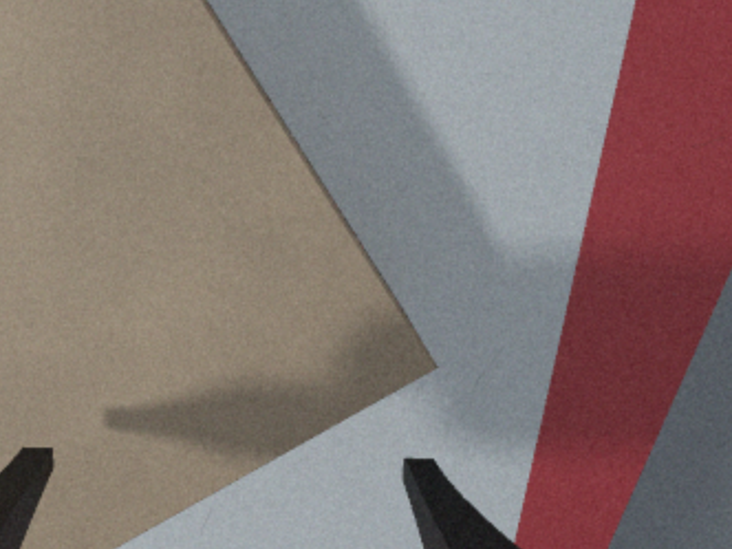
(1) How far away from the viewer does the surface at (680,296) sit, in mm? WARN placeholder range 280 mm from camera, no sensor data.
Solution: Its depth is about 228 mm.
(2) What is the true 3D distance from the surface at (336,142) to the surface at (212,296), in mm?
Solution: That's roughly 65 mm.
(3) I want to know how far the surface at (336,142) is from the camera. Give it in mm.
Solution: Estimated at 193 mm.
